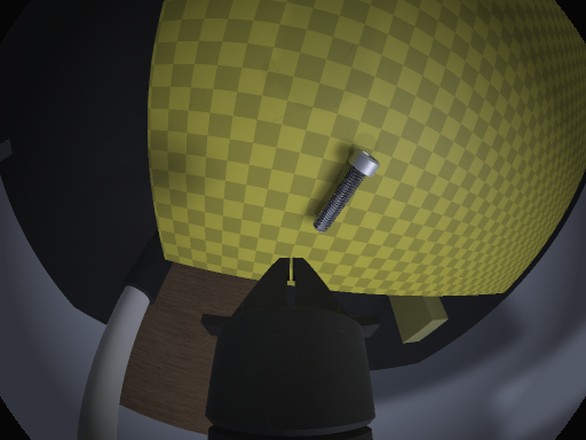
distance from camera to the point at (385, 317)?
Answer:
215.7 centimeters
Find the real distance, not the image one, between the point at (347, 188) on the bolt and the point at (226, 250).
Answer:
19.6 centimeters
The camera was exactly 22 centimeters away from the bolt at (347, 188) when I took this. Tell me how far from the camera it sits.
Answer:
22 centimeters
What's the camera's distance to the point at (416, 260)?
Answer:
32.4 centimeters
